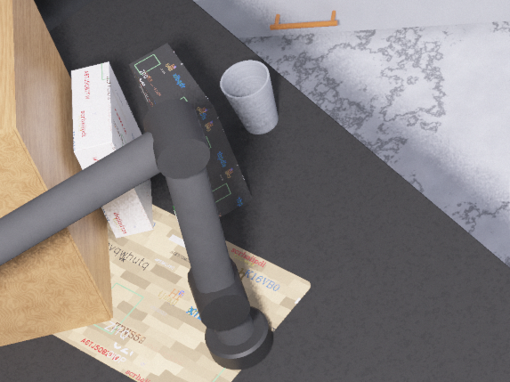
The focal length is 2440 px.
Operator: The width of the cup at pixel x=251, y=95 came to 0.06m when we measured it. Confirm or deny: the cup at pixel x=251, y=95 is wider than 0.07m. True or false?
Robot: false
